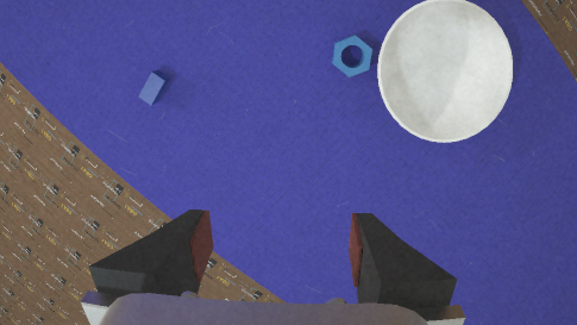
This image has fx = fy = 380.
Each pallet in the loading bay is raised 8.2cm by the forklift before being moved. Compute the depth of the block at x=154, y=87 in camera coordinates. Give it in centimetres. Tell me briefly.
The distance from the camera to the block at x=154, y=87 is 40.1cm.
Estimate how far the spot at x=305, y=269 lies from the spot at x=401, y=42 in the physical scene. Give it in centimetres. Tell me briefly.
Straight-line distance, the spot at x=401, y=42 to the spot at x=305, y=269: 31.8cm.
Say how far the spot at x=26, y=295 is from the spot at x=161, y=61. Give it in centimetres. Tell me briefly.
From the spot at x=26, y=295 to the spot at x=161, y=61 it is 187.8cm.
